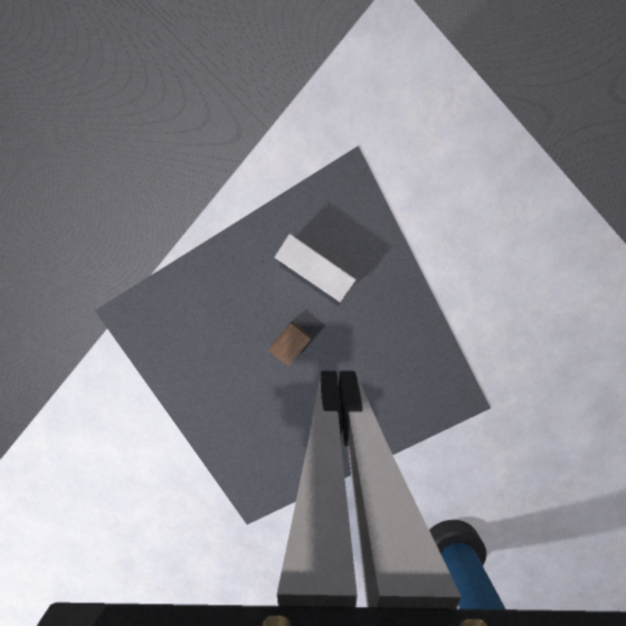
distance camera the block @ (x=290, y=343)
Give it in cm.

36.3 cm.

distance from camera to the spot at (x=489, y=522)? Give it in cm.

43 cm.

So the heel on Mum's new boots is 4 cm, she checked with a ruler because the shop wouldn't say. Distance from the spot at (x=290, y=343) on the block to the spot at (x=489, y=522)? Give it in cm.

43.4 cm.

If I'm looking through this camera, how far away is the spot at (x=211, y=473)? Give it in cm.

42.5 cm.

